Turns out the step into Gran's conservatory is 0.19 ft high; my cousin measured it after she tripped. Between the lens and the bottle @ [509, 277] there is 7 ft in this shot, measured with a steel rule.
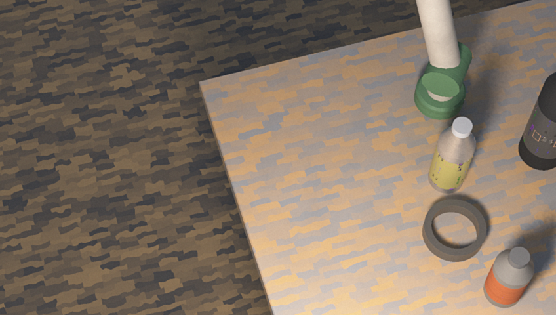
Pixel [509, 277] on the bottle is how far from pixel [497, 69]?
2 ft
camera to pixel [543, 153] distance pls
8 ft.
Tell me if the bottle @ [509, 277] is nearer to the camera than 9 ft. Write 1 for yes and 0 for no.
1
